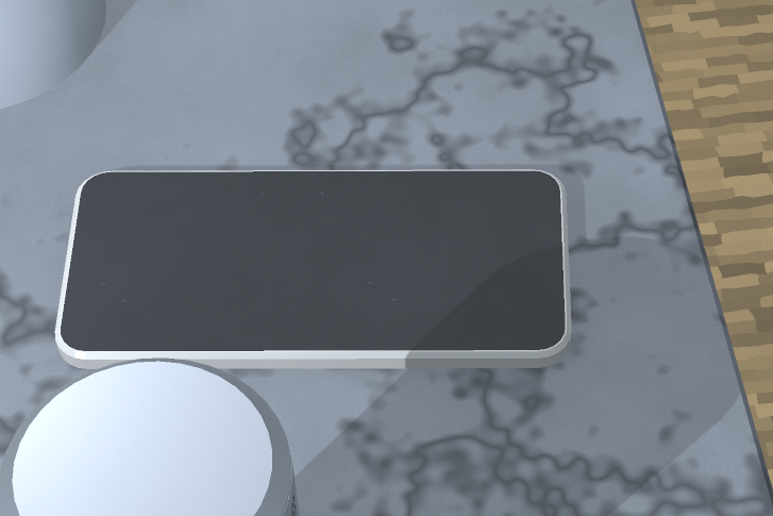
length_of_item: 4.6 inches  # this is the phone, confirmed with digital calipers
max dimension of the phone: 4.6 inches
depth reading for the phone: 18.1 inches
